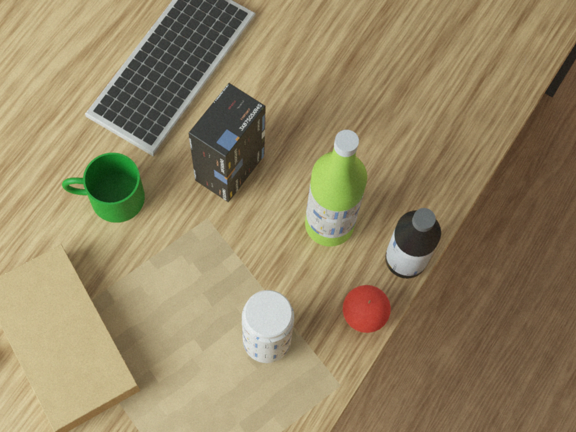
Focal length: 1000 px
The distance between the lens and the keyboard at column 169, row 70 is 161 cm.
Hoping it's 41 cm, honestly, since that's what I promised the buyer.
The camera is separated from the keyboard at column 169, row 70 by 161 cm.
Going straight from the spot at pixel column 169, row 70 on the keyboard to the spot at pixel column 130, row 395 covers 52 cm.
